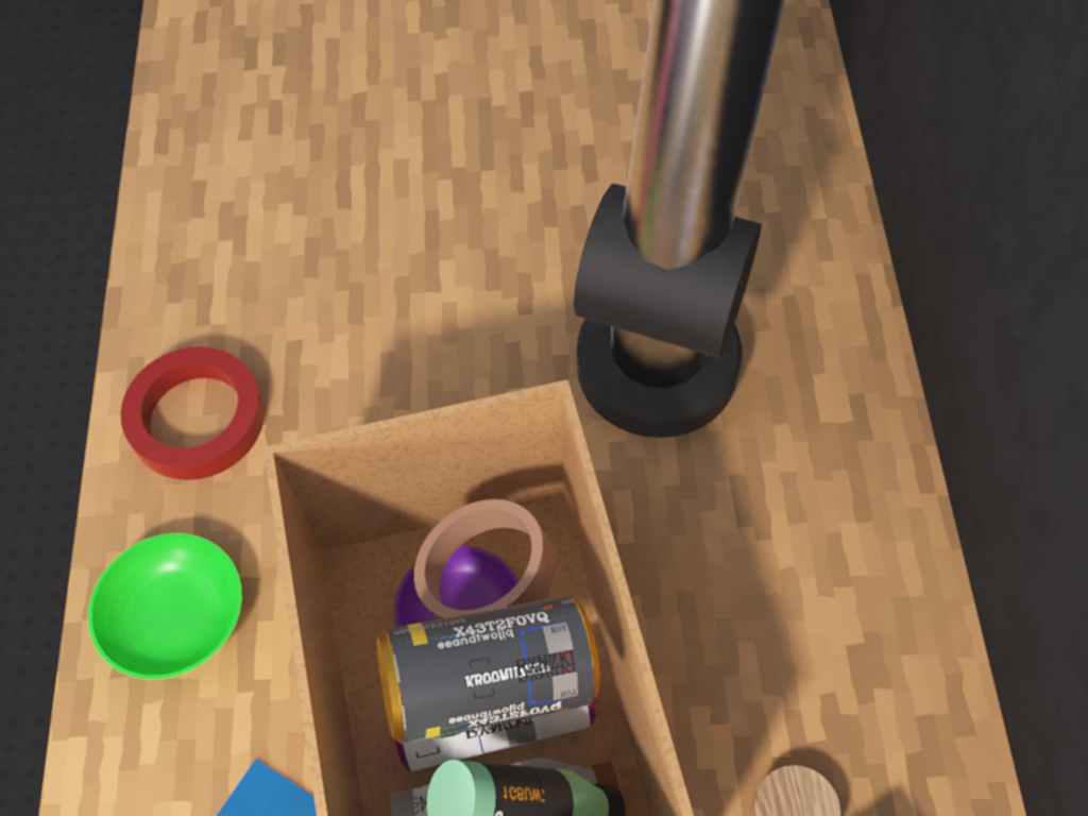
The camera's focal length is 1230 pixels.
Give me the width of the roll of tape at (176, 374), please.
Just about 0.107 metres.

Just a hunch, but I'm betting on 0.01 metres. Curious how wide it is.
I'd put it at 0.107 metres.

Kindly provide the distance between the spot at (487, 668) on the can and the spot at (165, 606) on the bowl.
roughly 0.325 metres

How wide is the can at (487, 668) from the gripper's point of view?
I'd estimate 0.064 metres.

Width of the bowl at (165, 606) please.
It measures about 0.109 metres.

